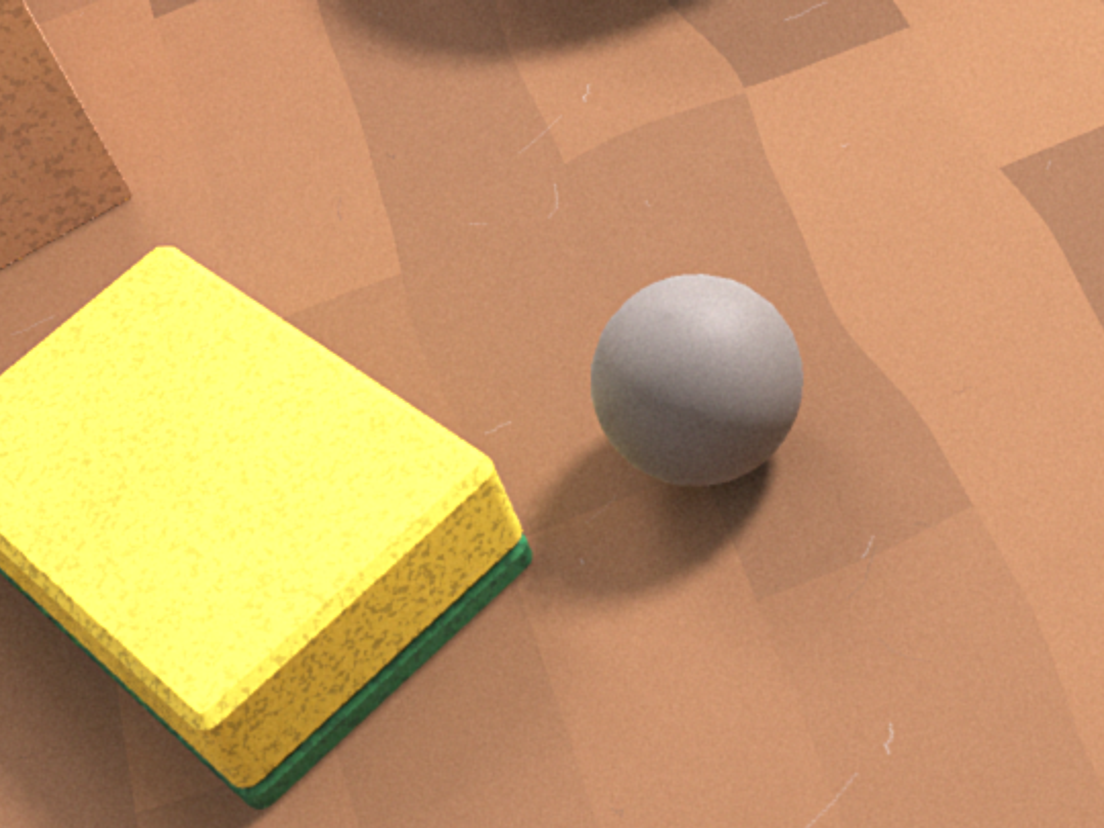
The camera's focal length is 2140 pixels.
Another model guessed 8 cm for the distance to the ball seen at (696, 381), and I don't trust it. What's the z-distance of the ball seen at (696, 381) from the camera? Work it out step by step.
Actual span ≈ 3.5 cm
Edges: (591, 380), (802, 380)
Span in the image = 802 - 591 = 211 px
Distance from the camera = focal length × actual span / span in the image = 2140 × 3.5 / 211 = 35.5 cm
